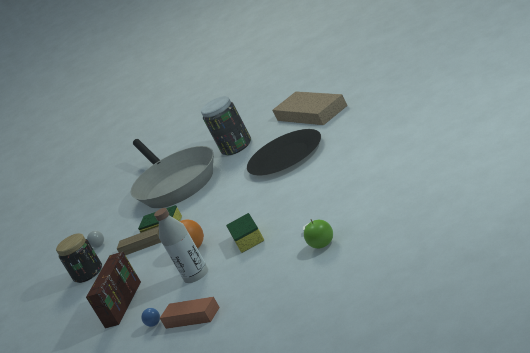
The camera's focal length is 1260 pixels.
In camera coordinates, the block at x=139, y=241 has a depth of 3.01m.
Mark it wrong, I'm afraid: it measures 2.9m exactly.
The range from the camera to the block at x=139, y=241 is 2.9m.
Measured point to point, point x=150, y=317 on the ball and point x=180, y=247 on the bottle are 0.17m apart.
